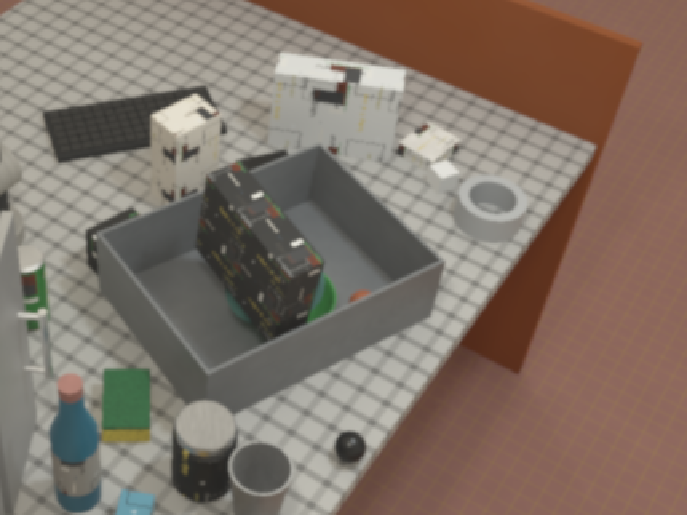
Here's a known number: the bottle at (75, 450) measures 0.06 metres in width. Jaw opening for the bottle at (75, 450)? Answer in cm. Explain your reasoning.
Physical size ≈ 6.0 cm (given)
No estimate is needed, so the answer is 6.0 cm.
